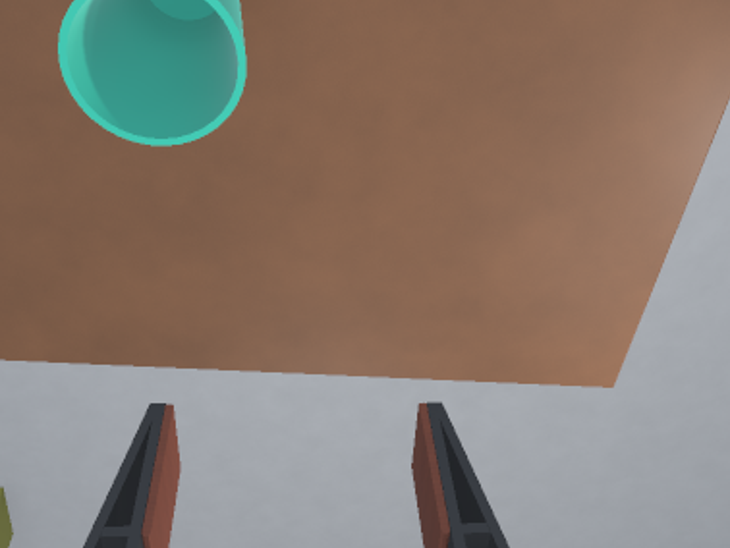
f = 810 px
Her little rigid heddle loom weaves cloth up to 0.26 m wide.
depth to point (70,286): 0.472 m
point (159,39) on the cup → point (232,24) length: 0.093 m
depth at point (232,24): 0.277 m
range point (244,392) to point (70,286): 1.353 m
